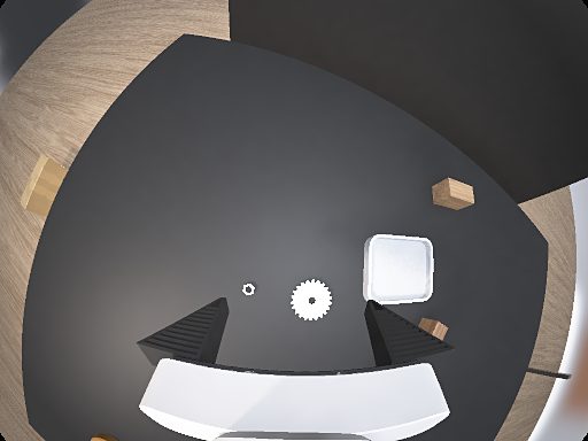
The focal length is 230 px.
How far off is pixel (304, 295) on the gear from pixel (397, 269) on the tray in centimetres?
14.3 centimetres.
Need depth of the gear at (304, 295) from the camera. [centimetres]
26.7 centimetres.
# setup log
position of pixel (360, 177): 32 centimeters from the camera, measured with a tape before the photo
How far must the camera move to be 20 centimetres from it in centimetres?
12 centimetres.
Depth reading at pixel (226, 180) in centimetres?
28.8 centimetres.
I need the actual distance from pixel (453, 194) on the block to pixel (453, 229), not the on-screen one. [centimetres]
7.6 centimetres.
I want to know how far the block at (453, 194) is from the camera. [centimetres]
29.1 centimetres.
